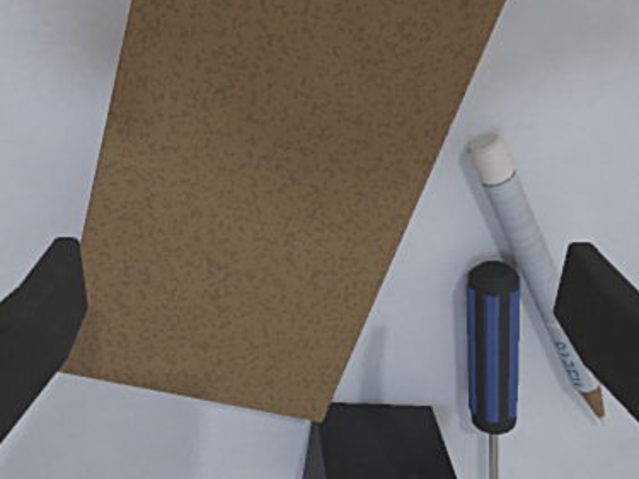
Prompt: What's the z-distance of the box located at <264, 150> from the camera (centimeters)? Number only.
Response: 20.6

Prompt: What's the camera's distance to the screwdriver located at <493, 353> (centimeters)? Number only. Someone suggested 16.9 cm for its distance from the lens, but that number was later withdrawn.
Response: 26.2

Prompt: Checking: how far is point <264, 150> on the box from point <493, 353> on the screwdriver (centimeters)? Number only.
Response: 11.5

